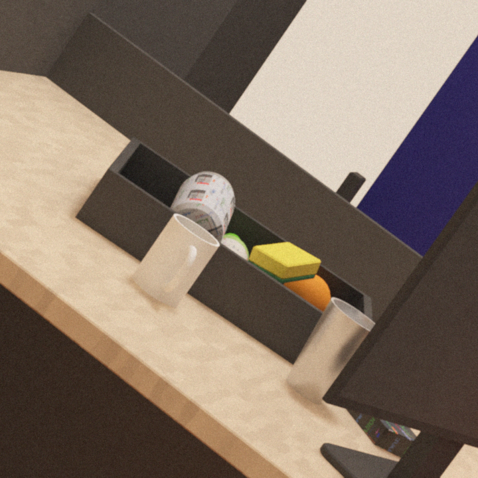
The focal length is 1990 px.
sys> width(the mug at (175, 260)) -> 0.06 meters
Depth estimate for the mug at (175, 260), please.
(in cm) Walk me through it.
Actual size = 6.0 cm (your figure)
Opposite edges: (152, 245), (197, 276)
Apparent size = sqrt((197 - 152)**2 + (276 - 245)**2) = 55 px
Distance from the camera = focal length * actual size / apparent size = 1990 * 6.0 / 55 = 217.1 cm
